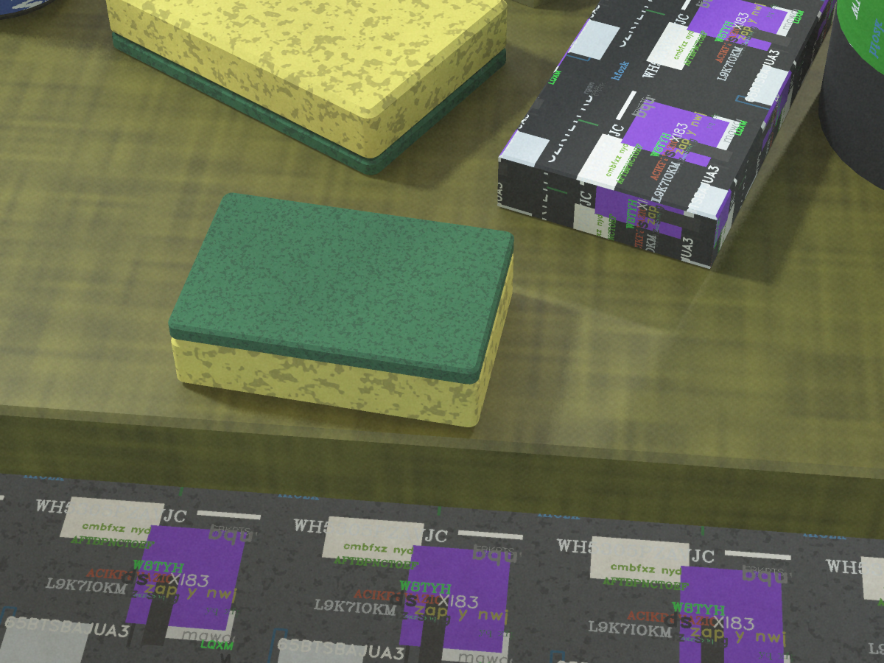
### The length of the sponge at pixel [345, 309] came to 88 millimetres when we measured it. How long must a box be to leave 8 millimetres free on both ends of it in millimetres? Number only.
104

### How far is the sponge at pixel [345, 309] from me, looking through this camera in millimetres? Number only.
489

